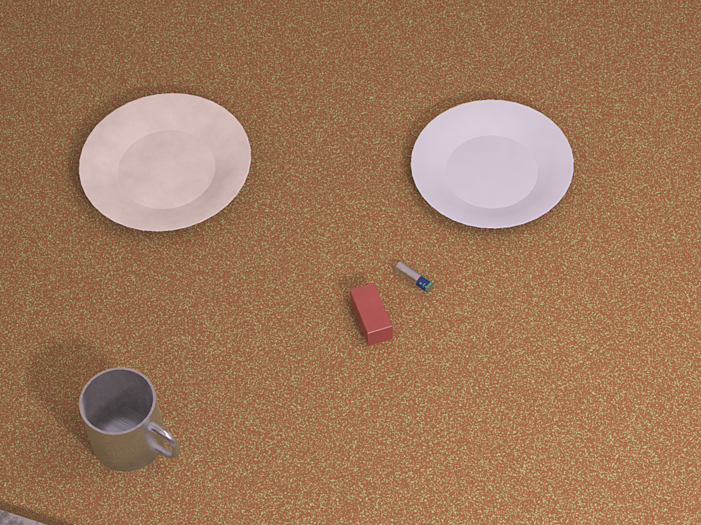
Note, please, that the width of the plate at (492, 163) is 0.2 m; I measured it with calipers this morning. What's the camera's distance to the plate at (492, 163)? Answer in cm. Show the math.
Physical span ≈ 20.0 cm (your figure)
Opposite edges: (411, 163), (573, 163)
Span in pixels = 573 − 411 = 162 px
Focal length ≈ 1780 px
Distance from the camera = focal length × physical span / span in pixels = 1780 × 20.0 / 162 = 219.8 cm
